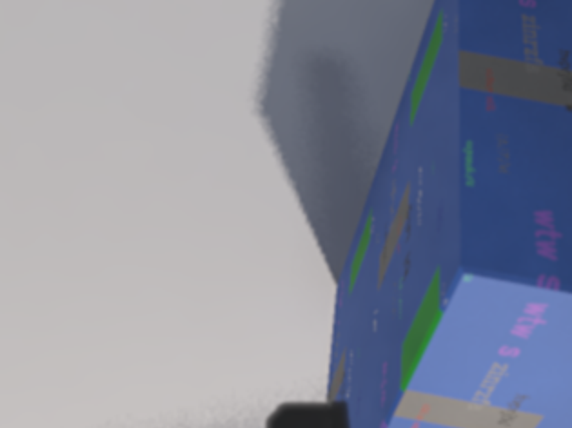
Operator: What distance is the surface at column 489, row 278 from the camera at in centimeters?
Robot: 15.7 centimetres.
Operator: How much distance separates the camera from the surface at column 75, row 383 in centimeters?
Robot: 37.4 centimetres.
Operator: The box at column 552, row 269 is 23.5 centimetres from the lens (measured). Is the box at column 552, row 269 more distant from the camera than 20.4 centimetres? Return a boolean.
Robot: True
